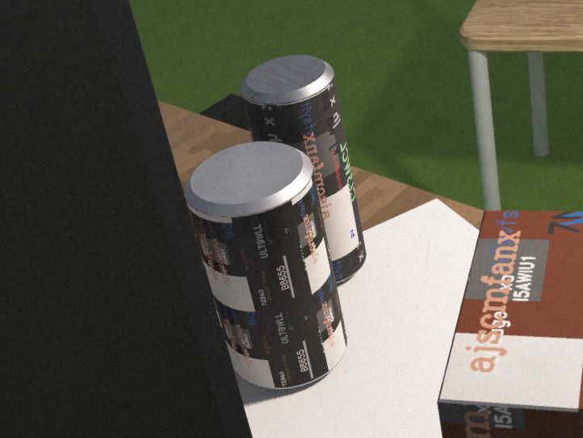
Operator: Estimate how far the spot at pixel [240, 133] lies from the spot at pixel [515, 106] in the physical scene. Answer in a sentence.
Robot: My estimate is 163 cm.
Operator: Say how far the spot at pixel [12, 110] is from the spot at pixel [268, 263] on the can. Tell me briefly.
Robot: 29 cm or so.
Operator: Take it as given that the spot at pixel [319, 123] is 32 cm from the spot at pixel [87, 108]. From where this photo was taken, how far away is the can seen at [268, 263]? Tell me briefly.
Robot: 51 cm.
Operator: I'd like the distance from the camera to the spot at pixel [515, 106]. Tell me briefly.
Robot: 228 cm.
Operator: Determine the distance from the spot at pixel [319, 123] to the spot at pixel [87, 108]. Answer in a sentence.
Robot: It's 32 cm, as stated.
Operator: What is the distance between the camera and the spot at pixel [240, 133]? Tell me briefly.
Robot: 80 cm from the camera.
